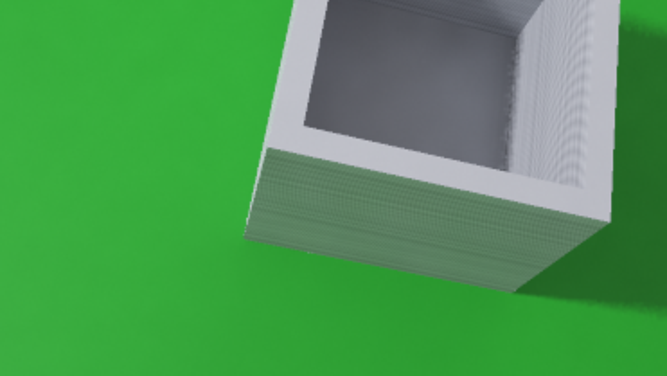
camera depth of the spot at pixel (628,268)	33 cm
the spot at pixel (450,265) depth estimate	30 cm
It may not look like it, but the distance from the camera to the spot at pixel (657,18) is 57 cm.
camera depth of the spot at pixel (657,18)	57 cm
